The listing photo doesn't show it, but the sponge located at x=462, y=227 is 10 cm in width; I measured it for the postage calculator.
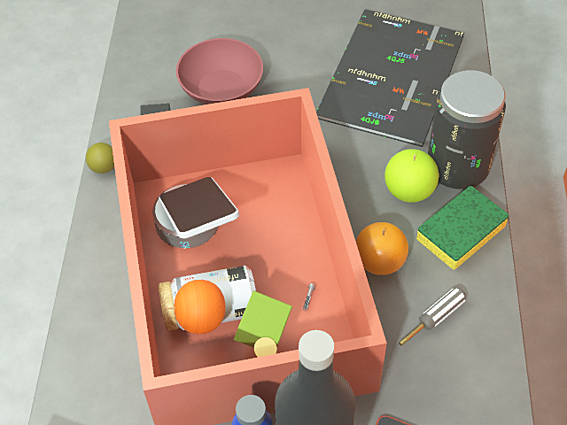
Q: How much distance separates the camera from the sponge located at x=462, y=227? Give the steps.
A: Actual size = 10.0 cm (from the question)
Edges: (445, 205), (480, 247)
Apparent size = √((480 - 445)² + (247 - 205)²) = 55 px
Focal length ≈ 930 px
Depth = focal length · actual size / apparent size = 930 · 10.0 / 55 = 169.1 cm
